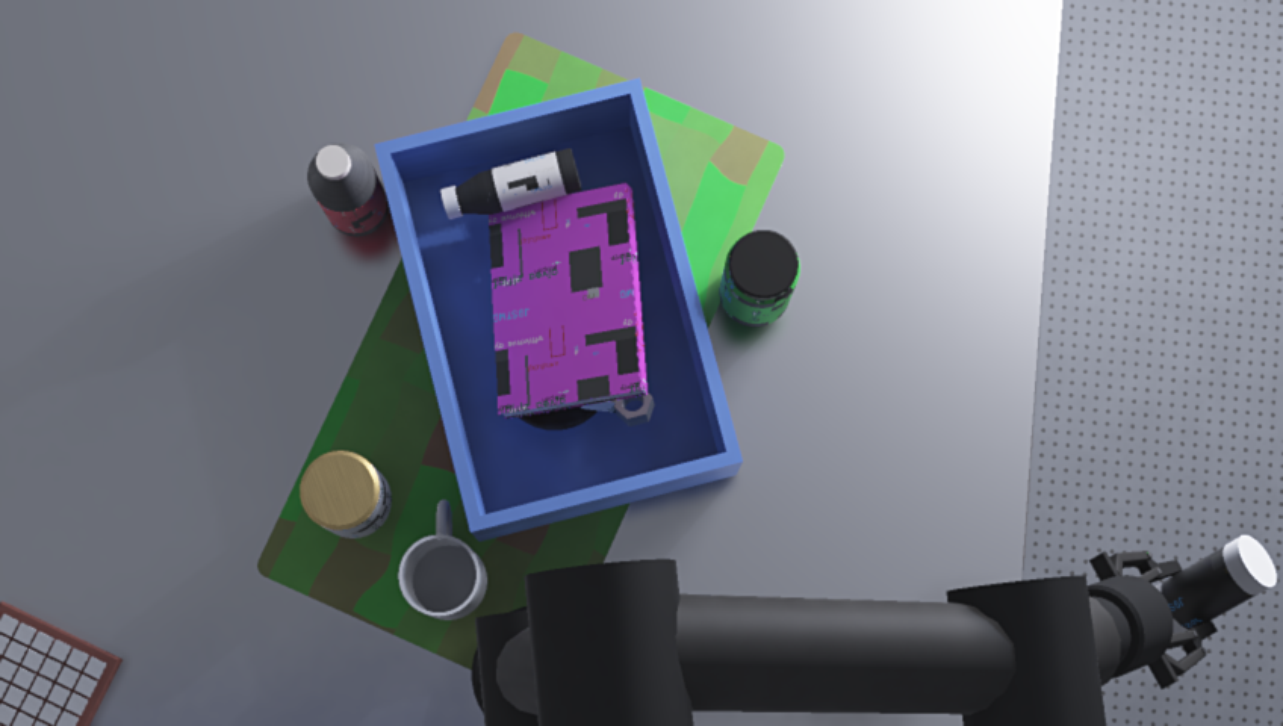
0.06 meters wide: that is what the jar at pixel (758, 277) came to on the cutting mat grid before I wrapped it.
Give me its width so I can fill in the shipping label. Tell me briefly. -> 0.06 meters
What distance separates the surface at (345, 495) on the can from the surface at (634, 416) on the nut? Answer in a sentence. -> It comes to 0.25 meters.
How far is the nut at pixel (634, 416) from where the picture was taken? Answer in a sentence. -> The camera is 1.77 meters from the nut at pixel (634, 416).
